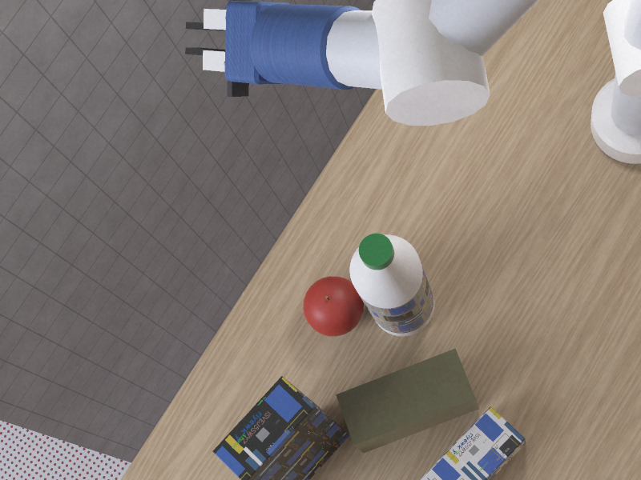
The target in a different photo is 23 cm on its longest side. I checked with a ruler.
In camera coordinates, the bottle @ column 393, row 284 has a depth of 104 cm.
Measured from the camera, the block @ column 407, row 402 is 111 cm away.
